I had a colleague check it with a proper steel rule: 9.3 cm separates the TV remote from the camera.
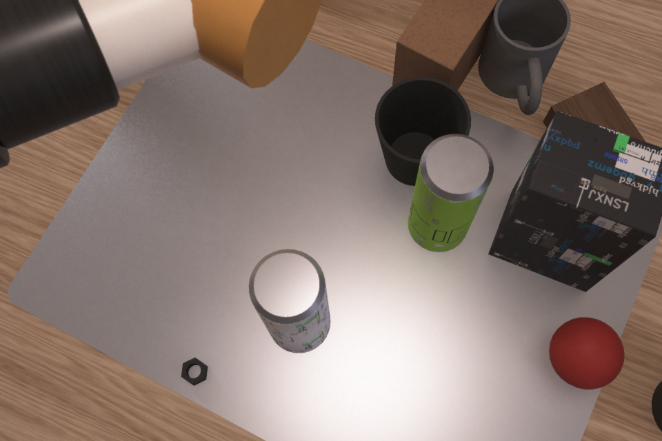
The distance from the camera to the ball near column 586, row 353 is 56.1 cm.
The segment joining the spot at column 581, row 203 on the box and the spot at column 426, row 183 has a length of 10.6 cm.
